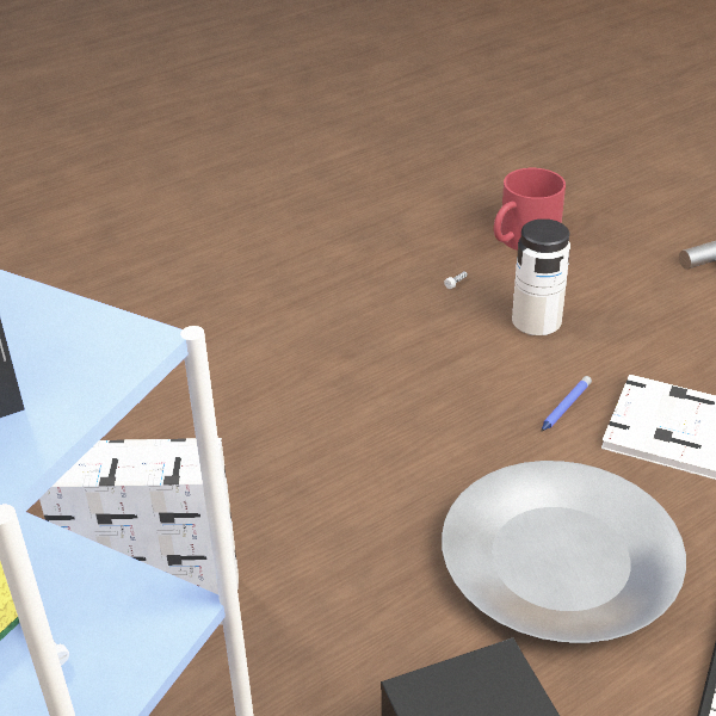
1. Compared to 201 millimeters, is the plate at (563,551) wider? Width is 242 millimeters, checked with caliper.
yes
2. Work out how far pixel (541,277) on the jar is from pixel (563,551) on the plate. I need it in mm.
376 millimeters
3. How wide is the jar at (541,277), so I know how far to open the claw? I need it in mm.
61 millimeters
